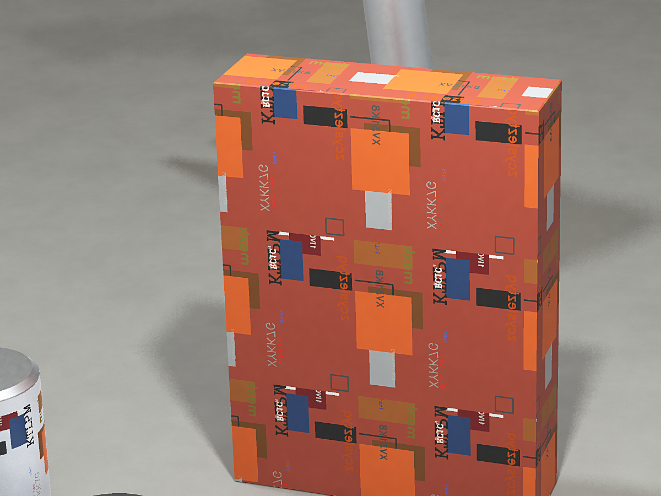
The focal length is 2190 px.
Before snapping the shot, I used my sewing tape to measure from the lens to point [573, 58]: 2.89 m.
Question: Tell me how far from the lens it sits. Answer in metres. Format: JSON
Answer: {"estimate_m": 2.89}

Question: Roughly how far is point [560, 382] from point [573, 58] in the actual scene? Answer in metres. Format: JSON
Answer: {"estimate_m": 0.93}

